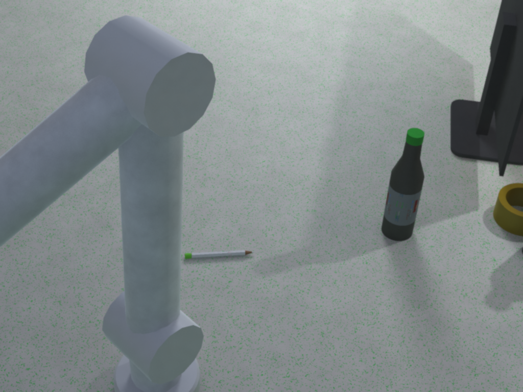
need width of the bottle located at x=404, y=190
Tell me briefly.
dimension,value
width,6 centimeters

6 centimeters wide.

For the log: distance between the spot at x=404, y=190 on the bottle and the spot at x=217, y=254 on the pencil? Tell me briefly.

37 centimeters

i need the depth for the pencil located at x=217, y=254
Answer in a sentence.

It's 148 centimeters away.

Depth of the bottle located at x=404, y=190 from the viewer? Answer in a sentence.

It's 145 centimeters away.

